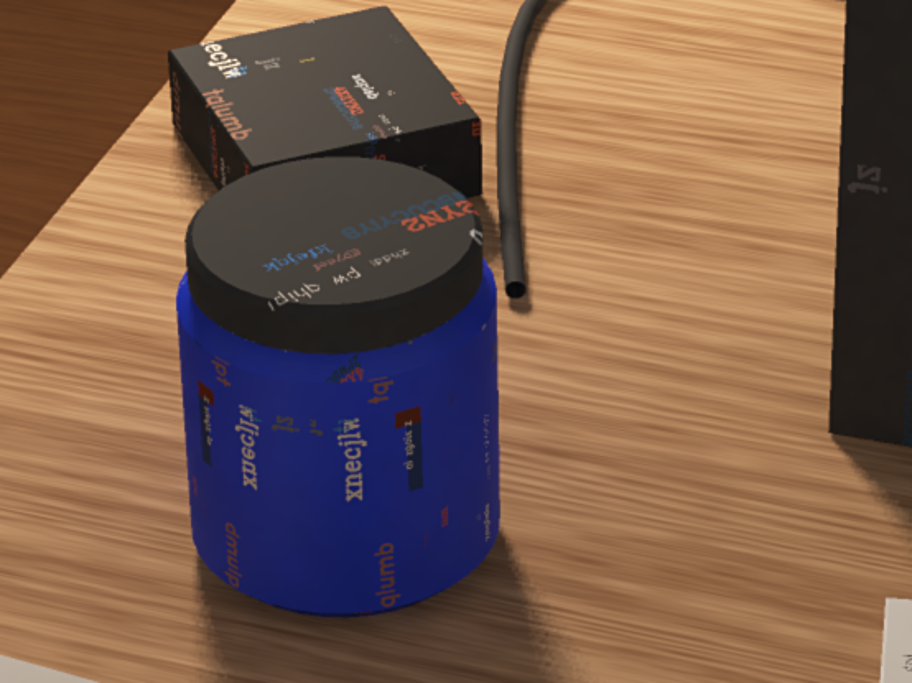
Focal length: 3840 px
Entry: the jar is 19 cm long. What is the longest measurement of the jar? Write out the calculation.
Physical size = 19.0 cm (from the question)
No estimate is needed, so the answer is 19.0 cm.
